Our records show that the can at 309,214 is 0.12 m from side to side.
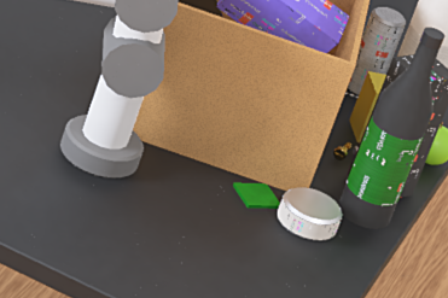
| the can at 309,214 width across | 0.12 m |
